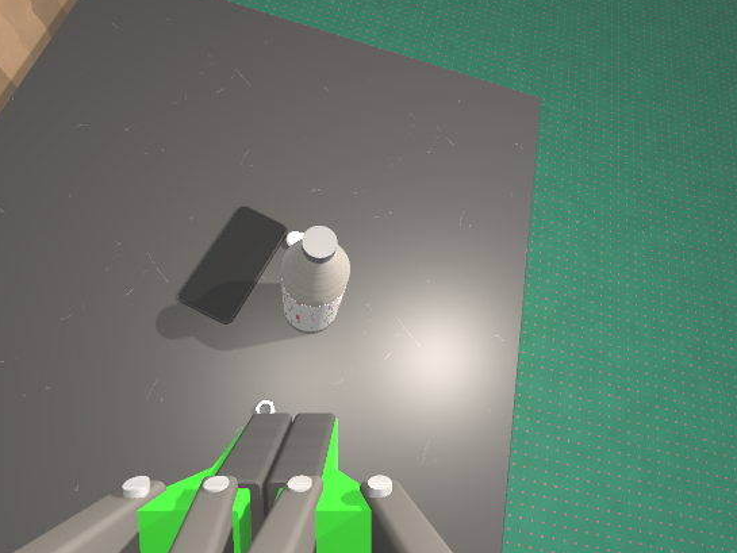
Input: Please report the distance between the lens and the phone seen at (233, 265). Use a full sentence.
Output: Measured from the camera, the phone seen at (233, 265) is 22.9 in away.
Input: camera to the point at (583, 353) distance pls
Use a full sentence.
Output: The distance from the camera to the point at (583, 353) is 54.7 in.
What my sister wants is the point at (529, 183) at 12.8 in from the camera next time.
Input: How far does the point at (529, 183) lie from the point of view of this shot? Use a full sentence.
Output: The z-distance from the camera to the point at (529, 183) is 27.8 in.
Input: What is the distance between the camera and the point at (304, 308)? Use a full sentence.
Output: The camera sees the point at (304, 308) at a depth of 18.4 in.
